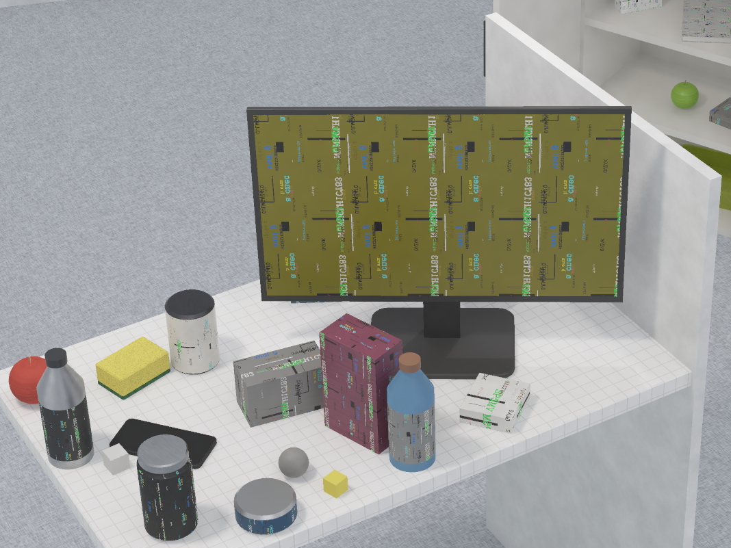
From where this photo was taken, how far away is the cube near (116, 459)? Depth: 284 cm.
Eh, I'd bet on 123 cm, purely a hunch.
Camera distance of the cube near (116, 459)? Approximately 284 cm.
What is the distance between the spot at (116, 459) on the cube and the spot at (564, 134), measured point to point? I'd say 78 cm.
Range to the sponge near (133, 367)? It's roughly 299 cm from the lens.
